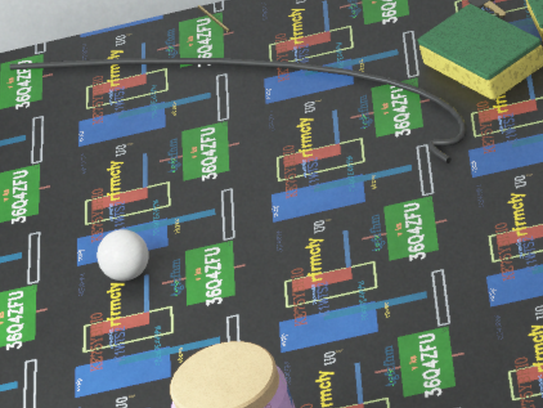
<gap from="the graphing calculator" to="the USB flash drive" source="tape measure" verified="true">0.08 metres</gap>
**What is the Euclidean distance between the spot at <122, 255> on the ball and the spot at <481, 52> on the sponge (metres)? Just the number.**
0.37

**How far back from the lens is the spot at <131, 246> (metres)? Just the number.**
2.84

